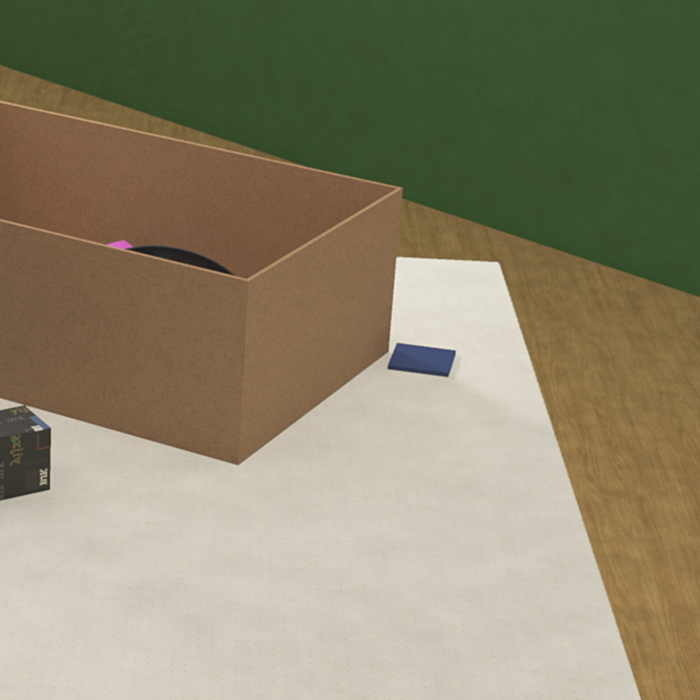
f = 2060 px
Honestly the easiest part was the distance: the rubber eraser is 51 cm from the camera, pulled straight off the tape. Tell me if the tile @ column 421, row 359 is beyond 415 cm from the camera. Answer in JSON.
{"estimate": false}
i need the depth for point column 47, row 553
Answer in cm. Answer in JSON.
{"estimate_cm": 208}
